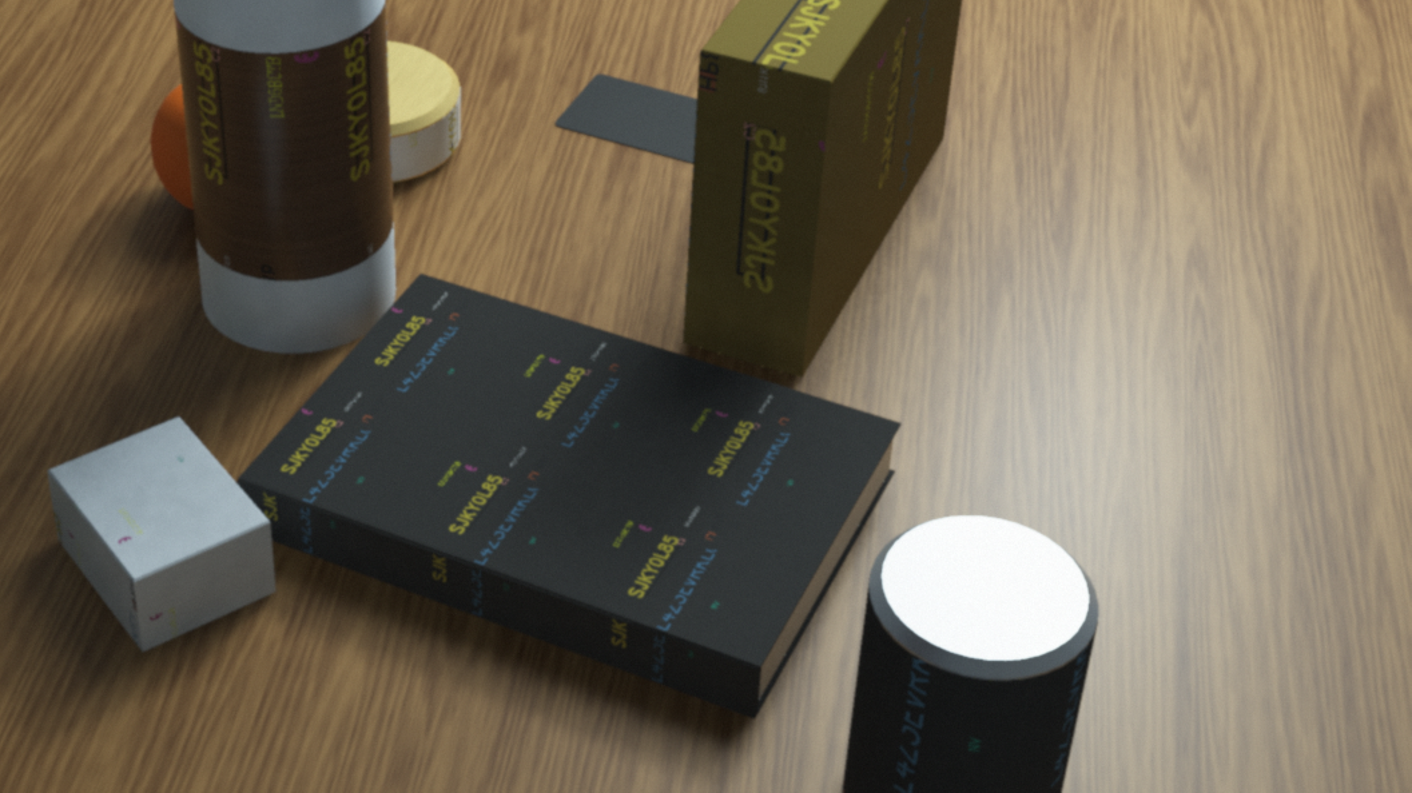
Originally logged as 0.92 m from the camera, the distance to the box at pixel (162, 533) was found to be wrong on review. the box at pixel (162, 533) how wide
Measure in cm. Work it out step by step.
Depth ≈ 91.9 cm
Endpoints: (78, 568), (244, 493)
Size in the image = √((244 - 78)² + (568 - 493)²) = 182 px
Focal length ≈ 2380 px
True size = depth × size in the image / focal length = 91.9 × 182 / 2380 = 7.0 cm
